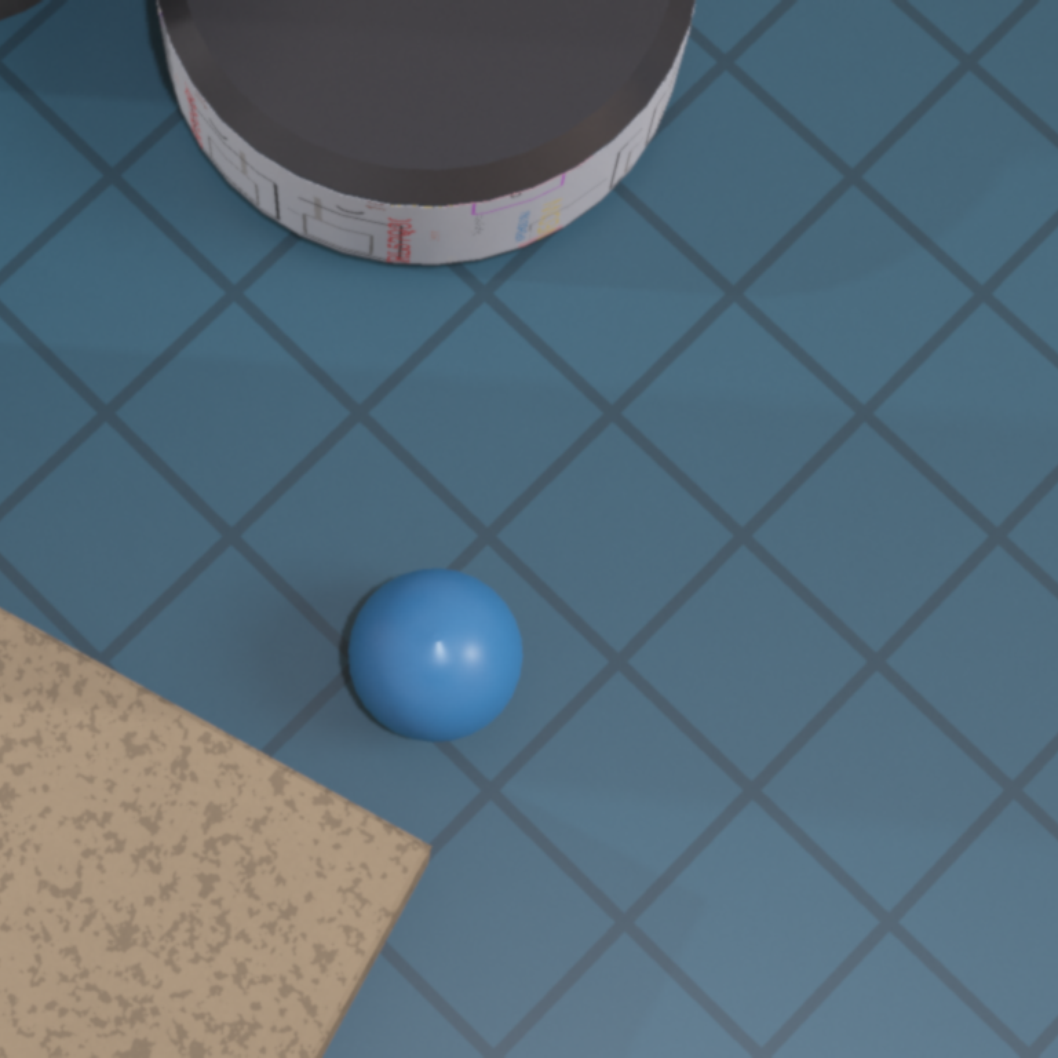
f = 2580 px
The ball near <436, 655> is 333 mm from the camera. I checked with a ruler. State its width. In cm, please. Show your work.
Distance from the camera ≈ 33.3 cm (from the question)
Opposite edges: (349, 655), (521, 655)
Size in pixels = 521 - 349 = 172 px
True size = distance from the camera × size in pixels / focal length = 33.3 × 172 / 2580 = 2.2 cm
